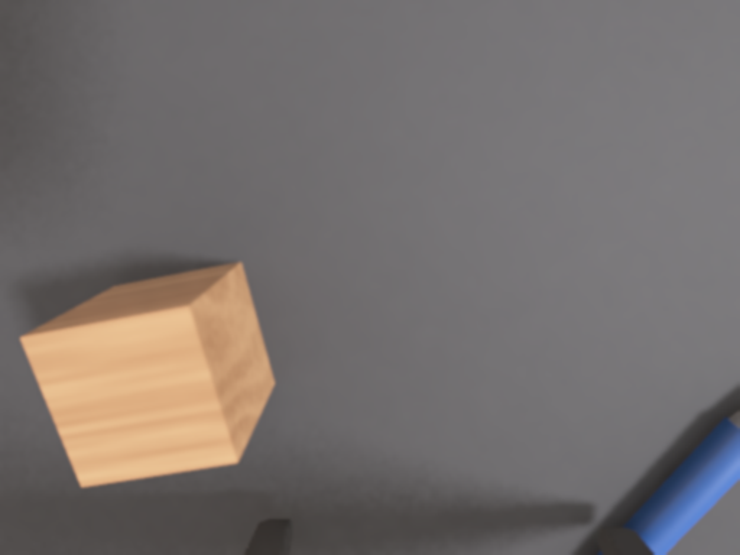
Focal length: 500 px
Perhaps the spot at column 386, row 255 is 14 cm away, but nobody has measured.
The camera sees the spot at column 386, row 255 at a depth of 9.3 cm.
